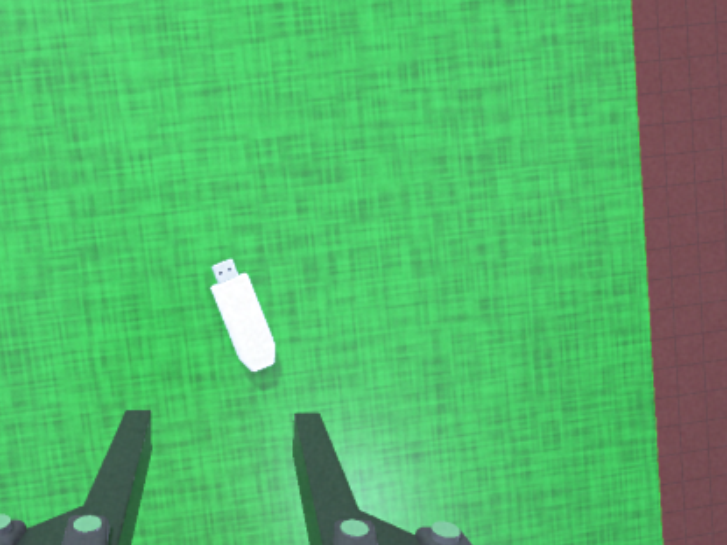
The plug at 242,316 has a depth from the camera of 24 cm.
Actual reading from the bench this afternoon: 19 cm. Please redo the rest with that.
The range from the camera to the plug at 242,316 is 19 cm.
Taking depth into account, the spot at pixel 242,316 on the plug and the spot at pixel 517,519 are 11 cm apart.
